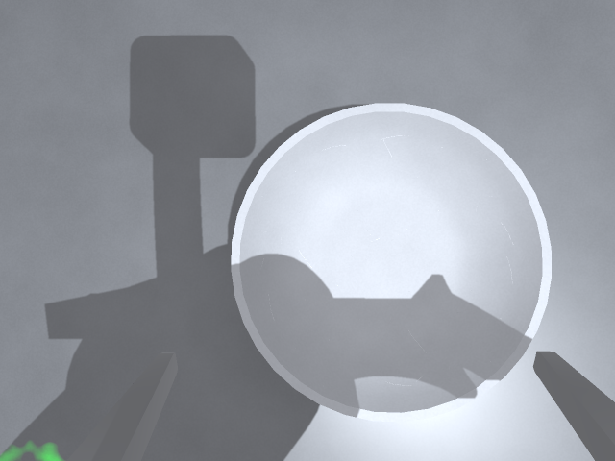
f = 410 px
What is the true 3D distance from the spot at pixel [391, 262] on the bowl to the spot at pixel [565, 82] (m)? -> The spot at pixel [391, 262] on the bowl and the spot at pixel [565, 82] are 0.102 metres apart.
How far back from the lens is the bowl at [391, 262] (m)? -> The range from the camera to the bowl at [391, 262] is 0.163 metres.
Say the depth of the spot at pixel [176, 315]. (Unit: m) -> The spot at pixel [176, 315] has a depth from the camera of 0.169 metres.
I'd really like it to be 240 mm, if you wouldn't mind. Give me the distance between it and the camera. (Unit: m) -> The distance from the camera to the spot at pixel [176, 315] is 0.169 metres.
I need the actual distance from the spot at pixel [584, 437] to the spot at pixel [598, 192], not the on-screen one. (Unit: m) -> A string stretched from the spot at pixel [584, 437] to the spot at pixel [598, 192] would measure 0.115 metres.
